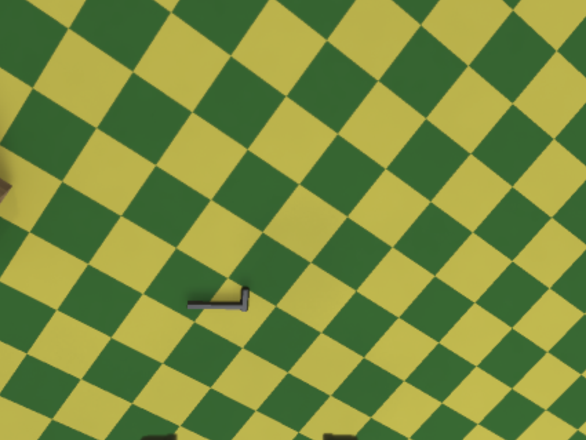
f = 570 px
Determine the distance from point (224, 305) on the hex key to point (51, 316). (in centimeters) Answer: 9 cm
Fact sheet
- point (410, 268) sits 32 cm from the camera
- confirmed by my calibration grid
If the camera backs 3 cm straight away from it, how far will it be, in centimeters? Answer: 35 cm
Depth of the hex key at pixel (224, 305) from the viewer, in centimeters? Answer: 31 cm
